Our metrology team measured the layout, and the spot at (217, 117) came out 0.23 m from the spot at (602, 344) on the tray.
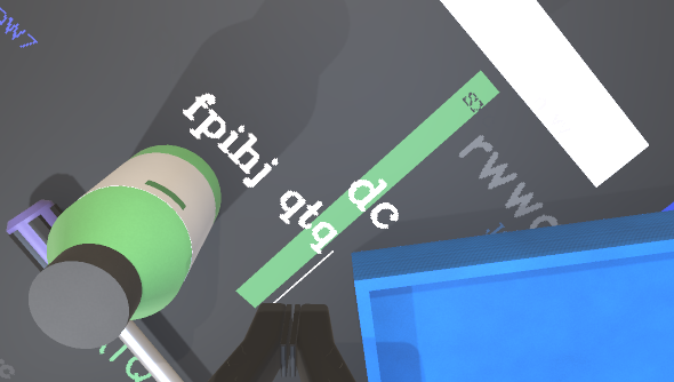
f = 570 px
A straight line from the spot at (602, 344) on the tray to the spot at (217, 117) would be 0.23 m long.
